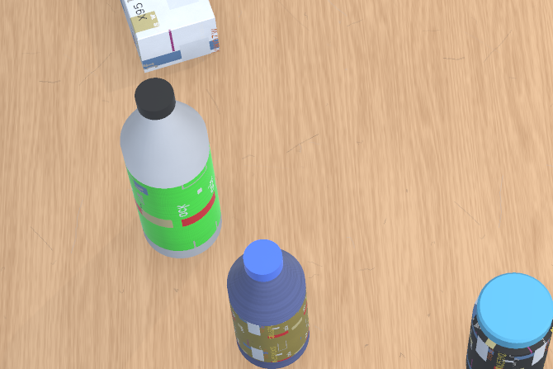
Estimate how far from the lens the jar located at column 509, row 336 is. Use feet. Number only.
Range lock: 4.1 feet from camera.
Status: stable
4.1
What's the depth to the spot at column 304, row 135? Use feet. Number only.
4.9
